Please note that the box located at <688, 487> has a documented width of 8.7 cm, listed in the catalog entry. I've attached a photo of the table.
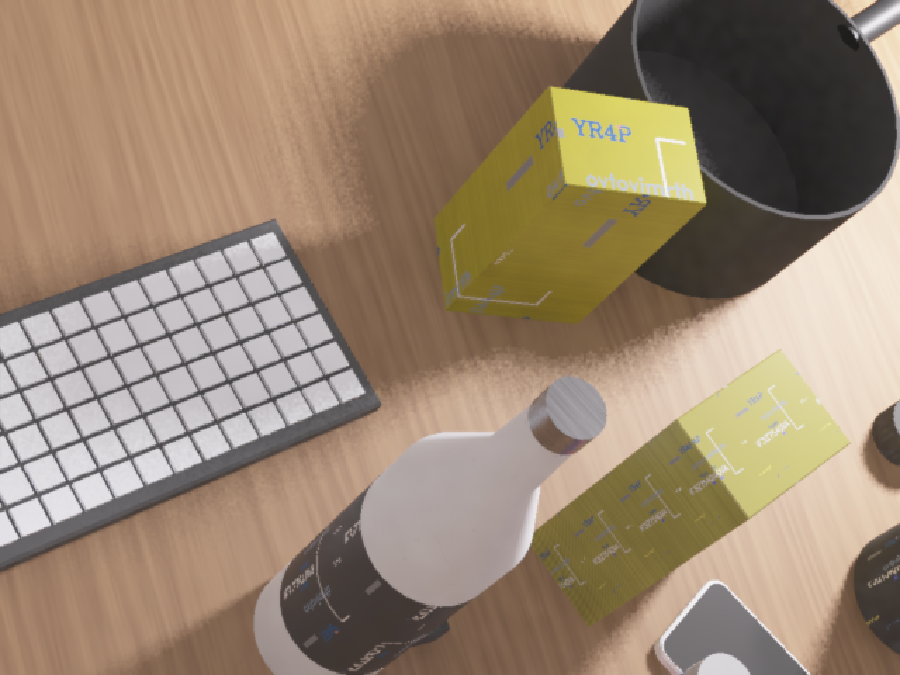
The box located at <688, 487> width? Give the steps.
True span = 8.7 cm (your figure)
So the width is 8.7 cm.
